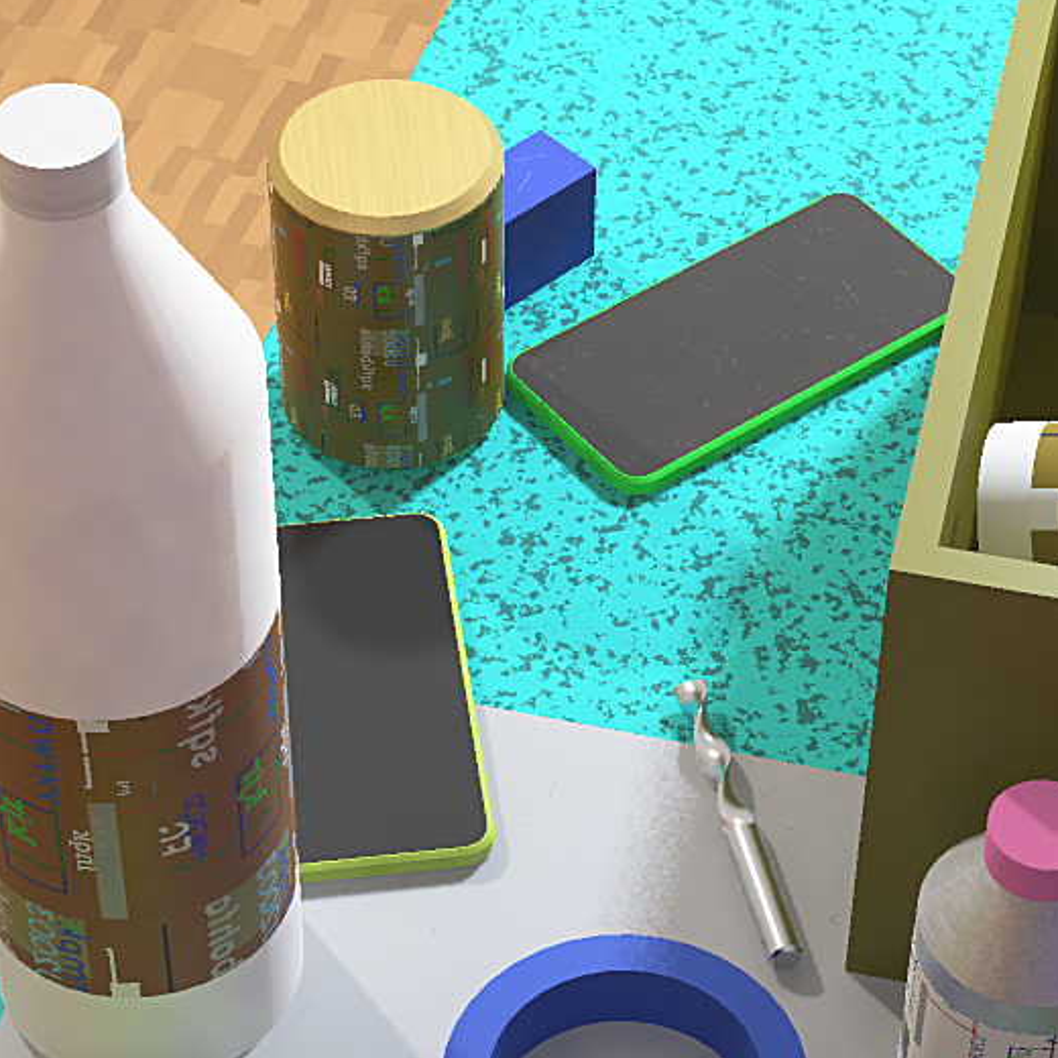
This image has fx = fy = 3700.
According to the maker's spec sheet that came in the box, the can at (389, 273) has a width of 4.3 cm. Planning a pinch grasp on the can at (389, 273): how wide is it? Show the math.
Actual span ≈ 4.3 cm (given)
So the width is 4.3 cm.
